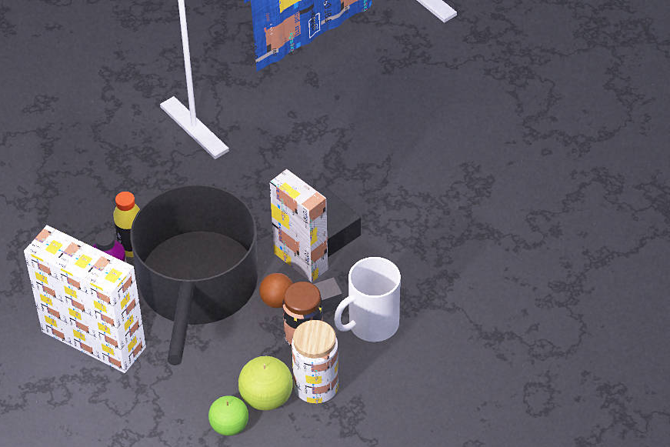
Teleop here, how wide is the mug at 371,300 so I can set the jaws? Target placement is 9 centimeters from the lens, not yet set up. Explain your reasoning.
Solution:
Distance from the camera ~ 292.7 cm
Edge pixels: (348, 290), (399, 308)
Apparent size = sqrt((399 - 348)**2 + (308 - 290)**2) = 54 px
Focal length ~ 1890 px
Real size = distance from the camera * apparent size / focal length = 292.7 * 54 / 1890 = 8.4 cm
